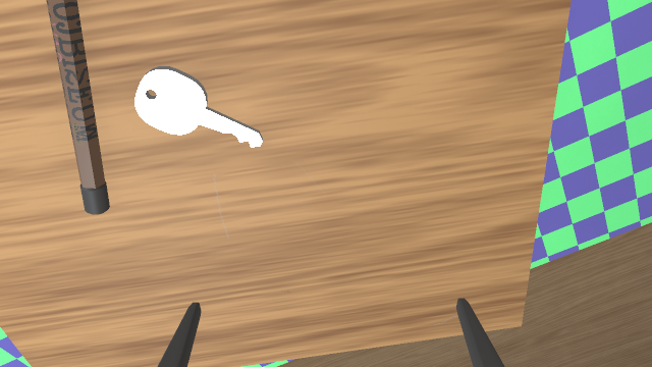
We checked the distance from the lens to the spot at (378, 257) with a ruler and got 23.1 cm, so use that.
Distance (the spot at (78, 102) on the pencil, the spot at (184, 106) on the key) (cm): 3.7
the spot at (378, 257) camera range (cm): 23.1
